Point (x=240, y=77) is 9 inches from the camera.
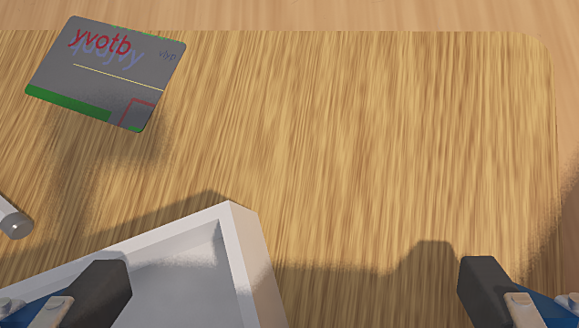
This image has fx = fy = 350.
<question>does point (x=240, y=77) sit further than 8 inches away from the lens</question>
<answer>yep</answer>
